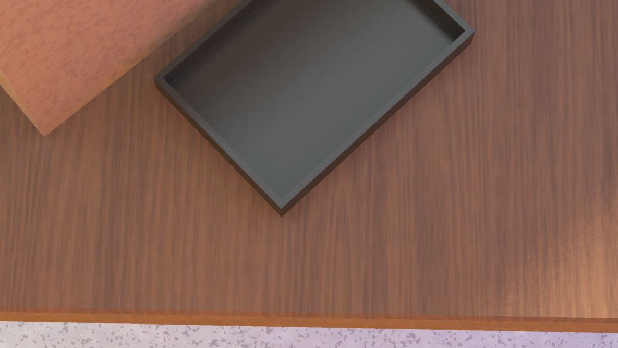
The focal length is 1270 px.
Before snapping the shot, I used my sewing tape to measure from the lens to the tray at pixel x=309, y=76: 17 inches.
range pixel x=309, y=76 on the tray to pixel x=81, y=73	3 inches.
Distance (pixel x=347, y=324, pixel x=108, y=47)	5 inches.
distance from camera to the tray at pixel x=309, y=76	17 inches.
